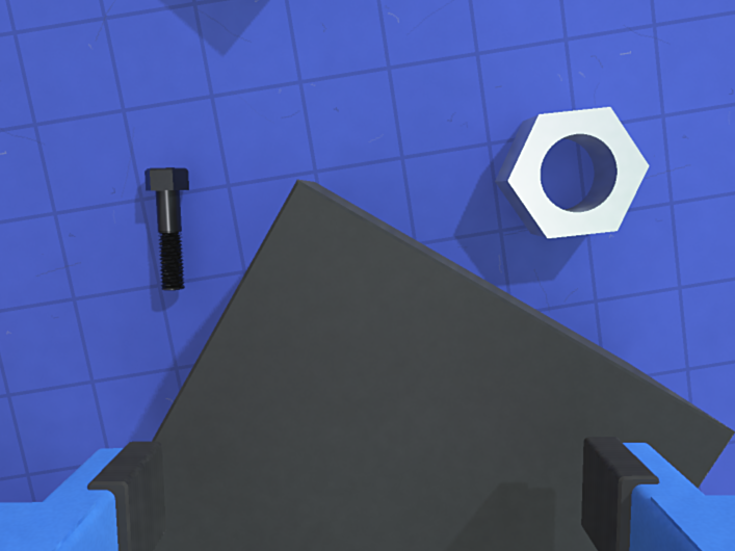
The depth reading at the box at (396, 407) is 0.164 m.
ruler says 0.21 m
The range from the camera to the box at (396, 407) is 0.21 m.
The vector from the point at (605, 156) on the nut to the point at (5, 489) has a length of 0.305 m.
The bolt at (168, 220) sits 0.275 m from the camera.
